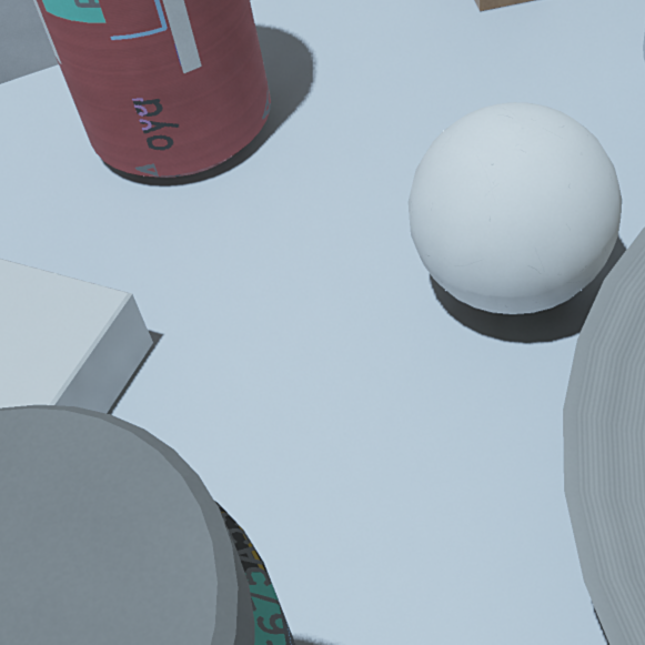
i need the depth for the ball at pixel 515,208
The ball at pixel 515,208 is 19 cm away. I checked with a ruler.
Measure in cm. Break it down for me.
Depth ~ 19.0 cm (as stated)
No estimate is needed, so the answer is 19.0 cm.
